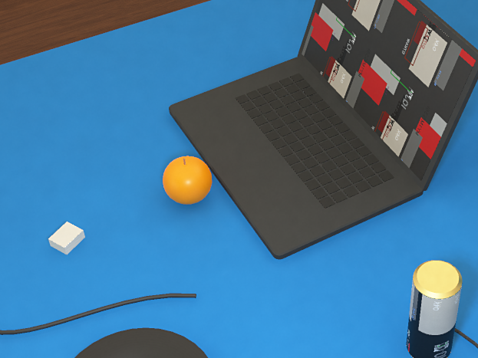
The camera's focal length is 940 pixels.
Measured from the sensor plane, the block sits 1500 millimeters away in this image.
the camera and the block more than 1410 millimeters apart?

yes

